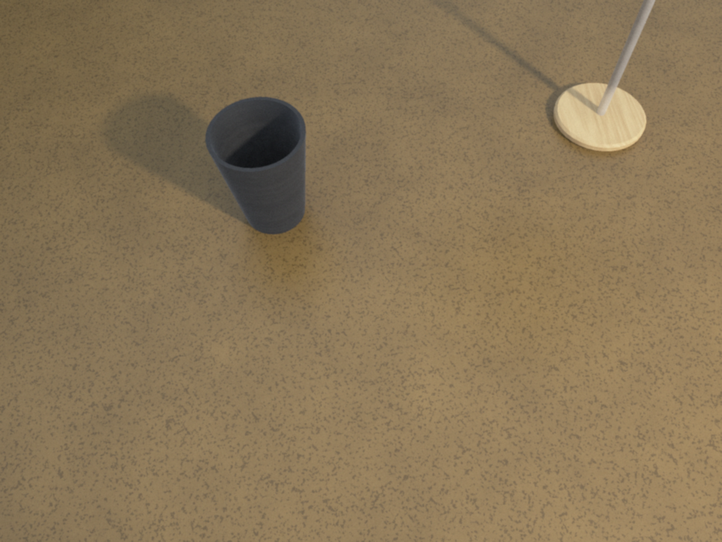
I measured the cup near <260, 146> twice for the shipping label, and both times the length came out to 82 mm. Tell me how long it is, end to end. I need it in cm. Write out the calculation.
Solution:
Actual size = 8.2 cm, as given
There's nothing to calculate: the length is 8.2 cm.
